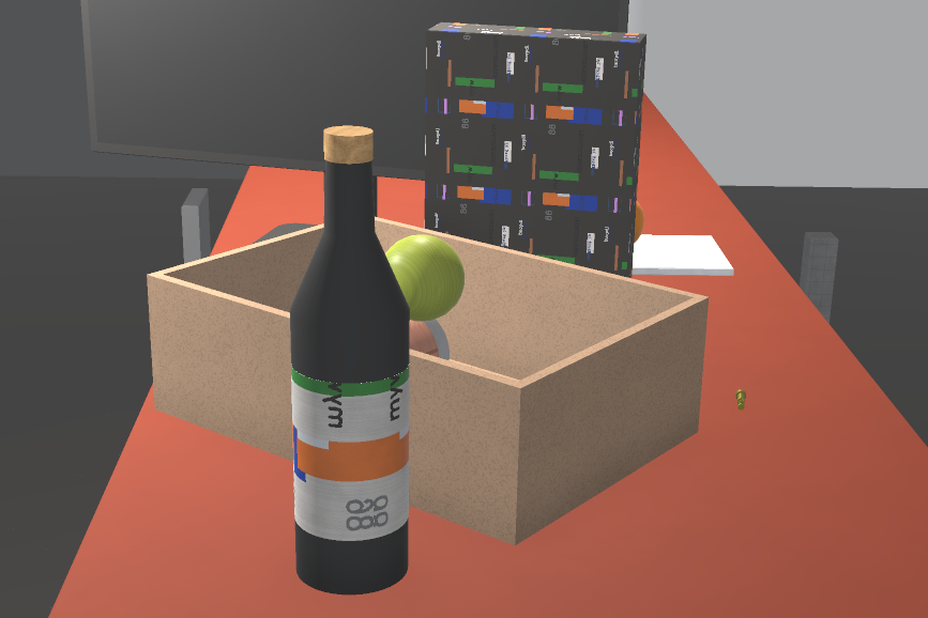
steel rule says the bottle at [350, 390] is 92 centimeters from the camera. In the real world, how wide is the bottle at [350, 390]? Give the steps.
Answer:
Distance = 92.0 cm (from the question)
Edge pixels: (291, 360), (409, 360)
Apparent span = 409 − 291 = 118 px
Focal length ≈ 1460 px
Actual span = distance × apparent span ÷ focal length = 92.0 × 118 ÷ 1460 = 7.4 cm
